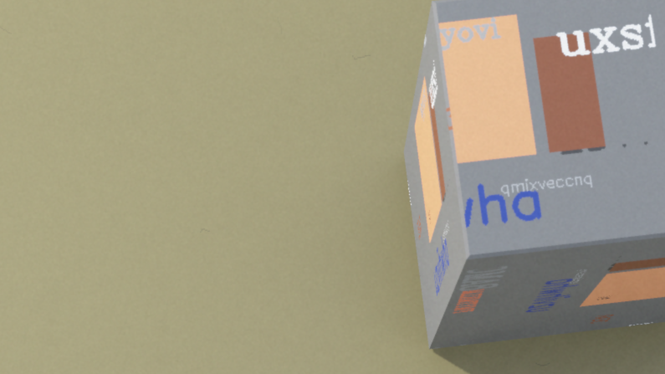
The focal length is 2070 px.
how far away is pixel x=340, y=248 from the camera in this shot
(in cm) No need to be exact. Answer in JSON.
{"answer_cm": 61}
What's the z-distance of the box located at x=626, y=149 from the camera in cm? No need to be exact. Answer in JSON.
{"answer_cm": 46}
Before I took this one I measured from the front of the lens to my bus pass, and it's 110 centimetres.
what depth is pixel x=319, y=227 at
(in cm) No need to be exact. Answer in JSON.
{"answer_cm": 61}
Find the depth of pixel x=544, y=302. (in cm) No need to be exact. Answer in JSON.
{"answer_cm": 54}
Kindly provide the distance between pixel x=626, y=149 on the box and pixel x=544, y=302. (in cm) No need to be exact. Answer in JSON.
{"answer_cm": 9}
